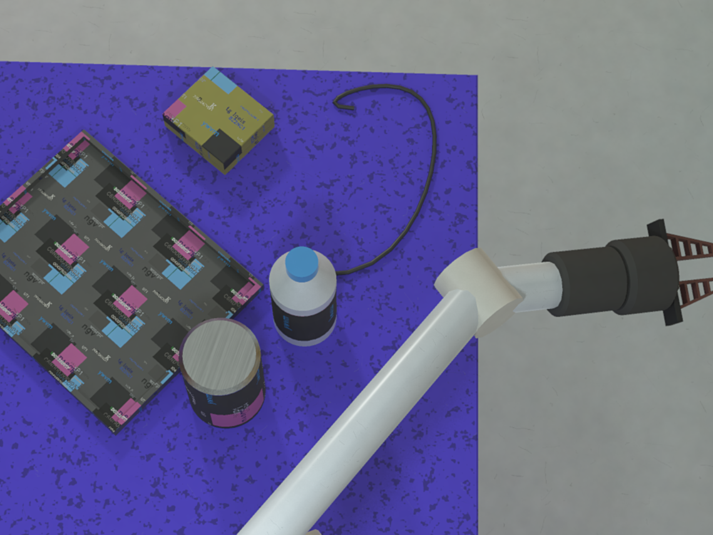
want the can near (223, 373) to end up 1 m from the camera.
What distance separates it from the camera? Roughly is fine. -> Maybe 1.4 m.
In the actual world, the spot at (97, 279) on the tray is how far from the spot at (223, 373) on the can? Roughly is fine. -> approx 0.2 m
